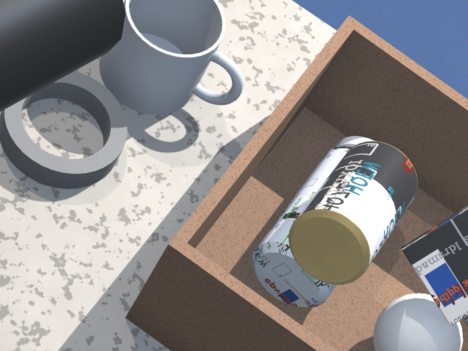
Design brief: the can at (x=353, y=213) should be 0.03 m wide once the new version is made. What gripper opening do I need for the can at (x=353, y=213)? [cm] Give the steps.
Distance ≈ 126.9 cm
Endpoints: (321, 187), (387, 237)
Size in pixels = √((387 - 321)² + (237 - 187)²) = 83 px
Focal length ≈ 1650 px
True size = distance × size in pixels / focal length = 126.9 × 83 / 1650 = 6.4 cm
